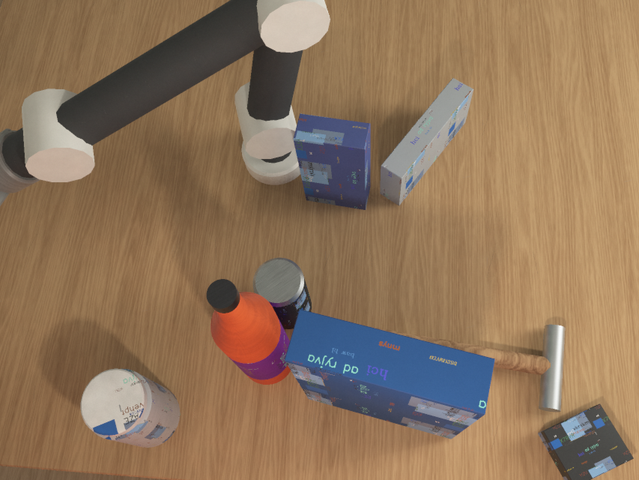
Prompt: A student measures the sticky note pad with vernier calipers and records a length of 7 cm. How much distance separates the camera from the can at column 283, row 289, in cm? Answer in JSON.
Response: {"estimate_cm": 79.9}

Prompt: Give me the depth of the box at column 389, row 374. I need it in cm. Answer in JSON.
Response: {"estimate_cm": 60.8}

